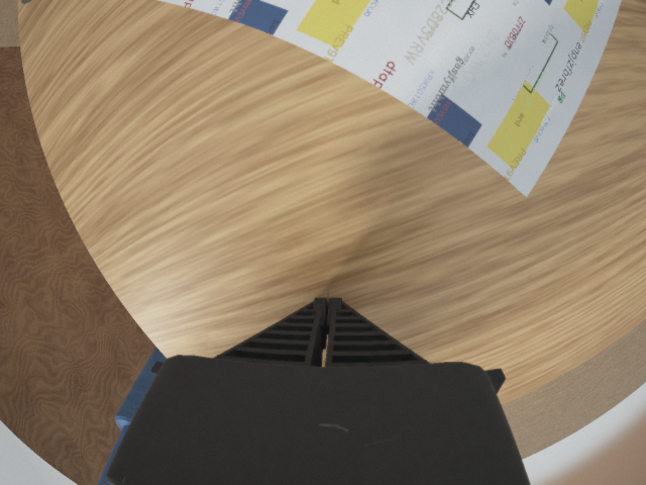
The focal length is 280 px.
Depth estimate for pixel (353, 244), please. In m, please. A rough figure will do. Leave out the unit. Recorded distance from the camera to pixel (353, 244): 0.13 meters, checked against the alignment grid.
0.13

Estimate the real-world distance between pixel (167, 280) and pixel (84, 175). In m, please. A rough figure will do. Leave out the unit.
0.08

